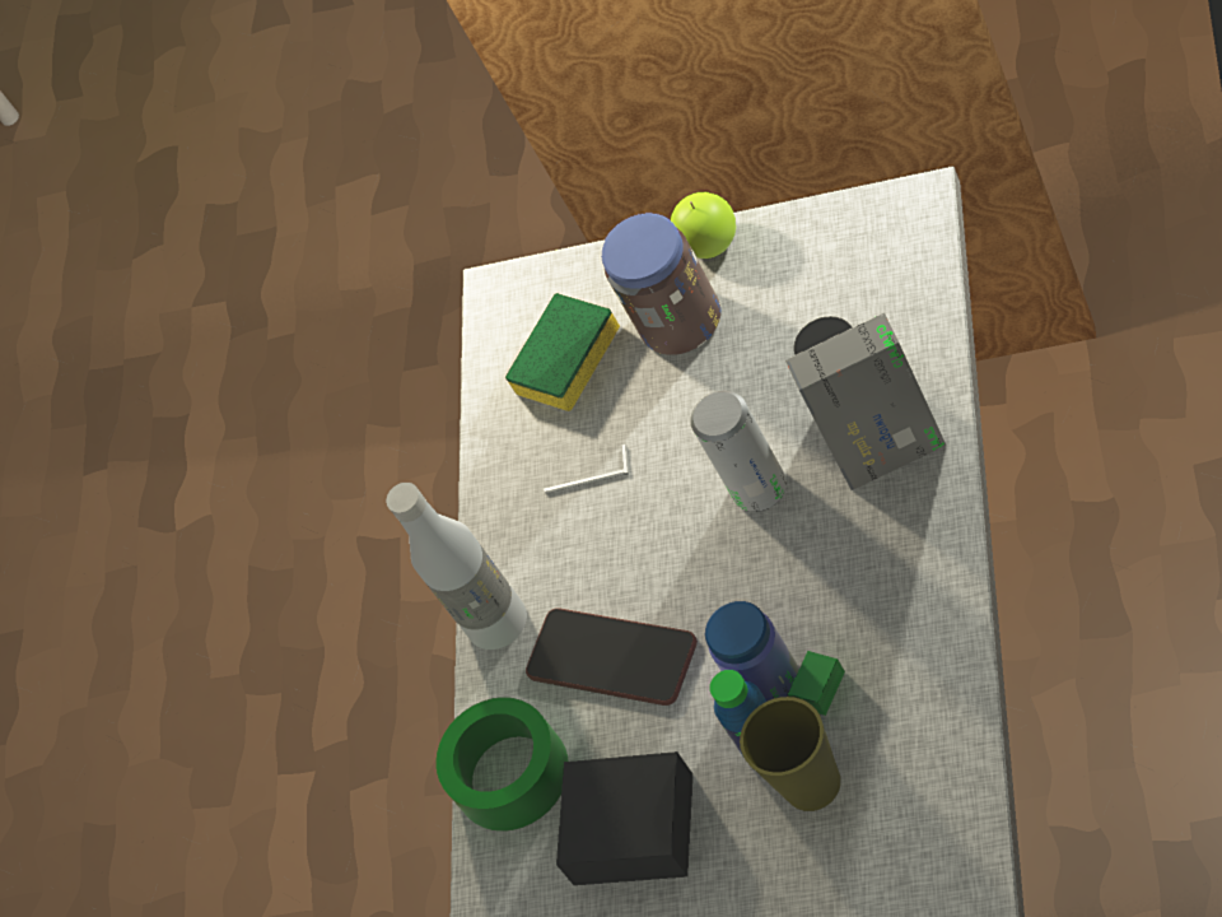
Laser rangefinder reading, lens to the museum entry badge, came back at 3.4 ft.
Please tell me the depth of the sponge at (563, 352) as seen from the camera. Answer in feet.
9.6
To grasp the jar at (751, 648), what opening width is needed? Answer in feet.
0.2
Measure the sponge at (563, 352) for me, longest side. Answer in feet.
0.4
